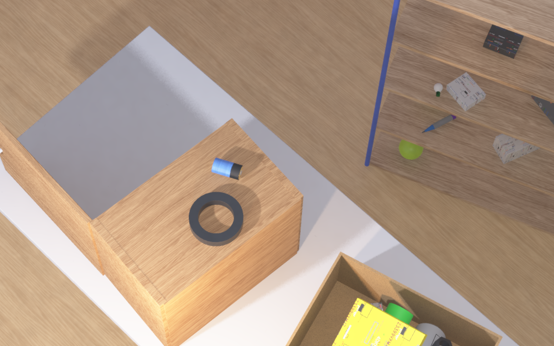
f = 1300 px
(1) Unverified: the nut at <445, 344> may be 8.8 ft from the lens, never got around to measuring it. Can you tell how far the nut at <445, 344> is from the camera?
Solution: Close to 9.4 ft.
